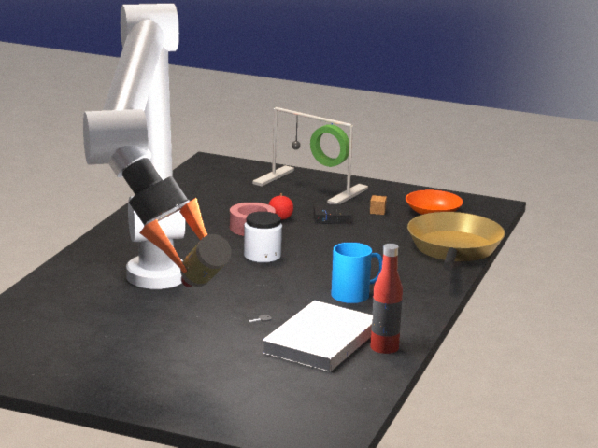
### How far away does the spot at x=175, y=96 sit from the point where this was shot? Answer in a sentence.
It's 25.9 ft away.

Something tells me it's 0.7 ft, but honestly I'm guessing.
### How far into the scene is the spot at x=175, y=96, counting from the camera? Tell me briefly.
Somewhere near 25.9 ft.

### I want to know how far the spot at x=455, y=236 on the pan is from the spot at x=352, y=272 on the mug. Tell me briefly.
Looks like 1.6 ft.

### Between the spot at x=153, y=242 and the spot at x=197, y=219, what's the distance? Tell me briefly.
Close to 0.3 ft.

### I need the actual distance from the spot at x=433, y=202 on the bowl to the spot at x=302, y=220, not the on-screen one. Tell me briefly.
~1.2 ft

